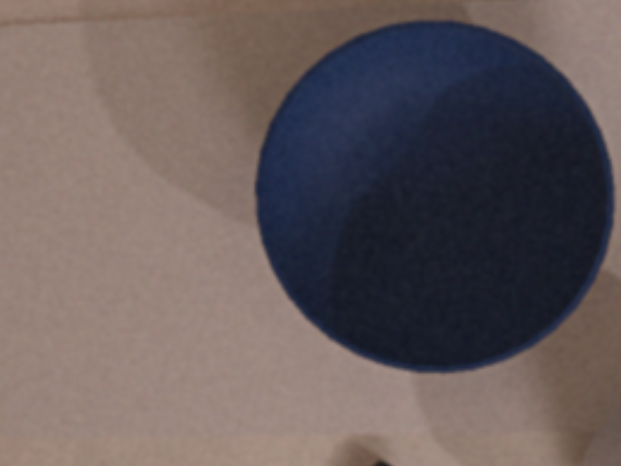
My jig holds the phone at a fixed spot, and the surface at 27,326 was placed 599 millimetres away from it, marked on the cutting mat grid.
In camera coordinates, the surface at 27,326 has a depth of 599 millimetres.
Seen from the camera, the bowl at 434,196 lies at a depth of 518 millimetres.
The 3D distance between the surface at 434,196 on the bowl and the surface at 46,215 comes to 246 millimetres.
